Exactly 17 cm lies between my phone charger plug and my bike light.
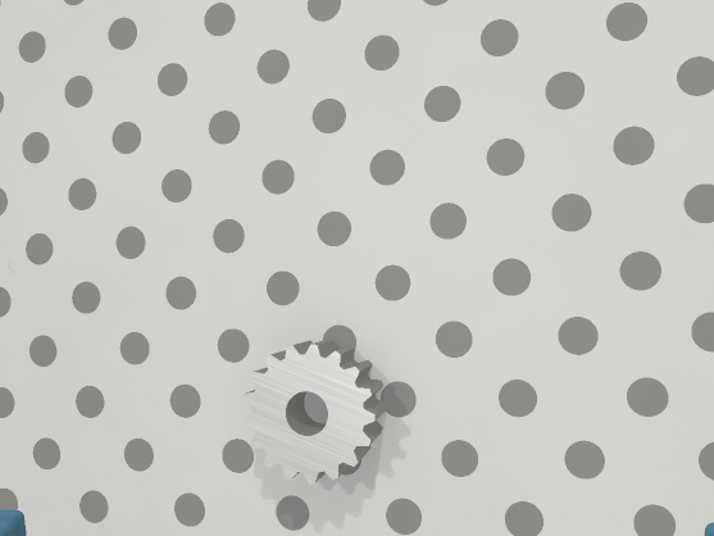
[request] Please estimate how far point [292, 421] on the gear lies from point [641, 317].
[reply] approximately 9 cm
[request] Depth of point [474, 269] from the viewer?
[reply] approximately 17 cm
